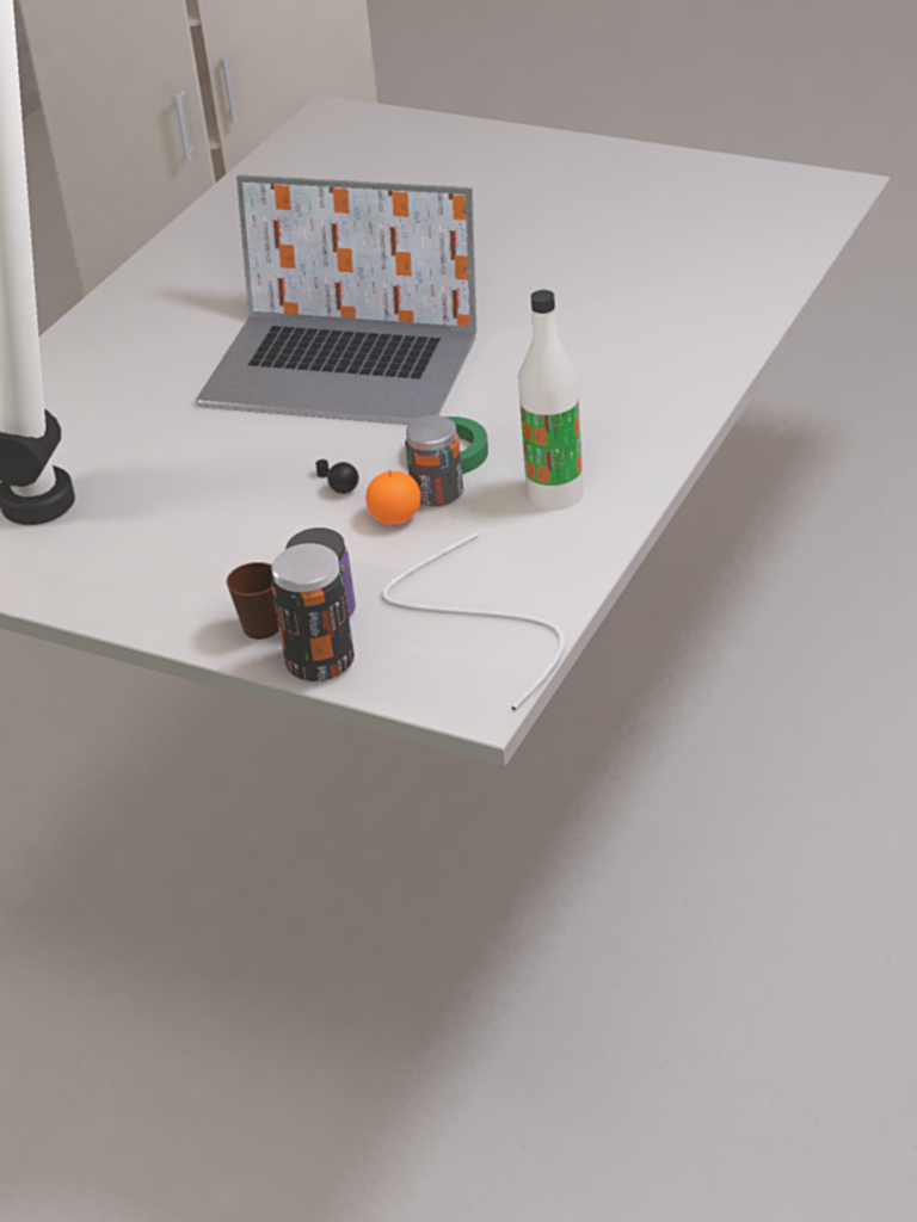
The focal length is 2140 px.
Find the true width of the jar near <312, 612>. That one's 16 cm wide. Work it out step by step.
Actual size = 16.0 cm (from the question)
Answer: 16.0 cm
